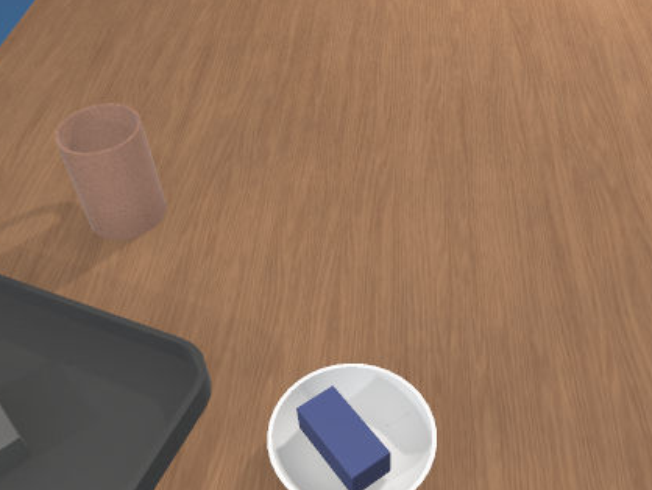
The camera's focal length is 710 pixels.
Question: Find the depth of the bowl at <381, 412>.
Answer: 494mm

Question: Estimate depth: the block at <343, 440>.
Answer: 449mm

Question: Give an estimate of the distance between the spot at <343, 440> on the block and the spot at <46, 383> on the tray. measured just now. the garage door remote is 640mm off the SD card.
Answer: 239mm

